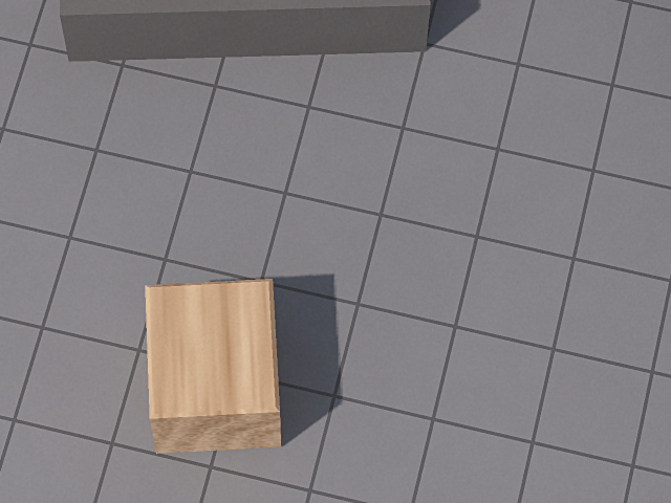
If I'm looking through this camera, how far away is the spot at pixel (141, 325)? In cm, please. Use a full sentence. Relative to the camera, the spot at pixel (141, 325) sits at a depth of 67.7 centimeters.
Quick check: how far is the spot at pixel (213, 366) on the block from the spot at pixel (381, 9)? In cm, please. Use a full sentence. Between the spot at pixel (213, 366) on the block and the spot at pixel (381, 9), the distance is 11.4 centimeters.
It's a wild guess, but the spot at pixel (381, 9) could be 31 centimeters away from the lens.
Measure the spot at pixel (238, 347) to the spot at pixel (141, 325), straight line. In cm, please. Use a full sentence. The 3D distance between the spot at pixel (238, 347) and the spot at pixel (141, 325) comes to 4.5 centimeters.
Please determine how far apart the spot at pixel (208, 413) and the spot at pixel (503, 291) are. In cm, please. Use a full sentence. Measured in 3D, the distance from the spot at pixel (208, 413) to the spot at pixel (503, 291) is 9.6 centimeters.
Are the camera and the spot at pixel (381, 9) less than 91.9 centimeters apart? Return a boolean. true
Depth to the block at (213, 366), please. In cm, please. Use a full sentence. The range from the camera to the block at (213, 366) is 63.9 centimeters.
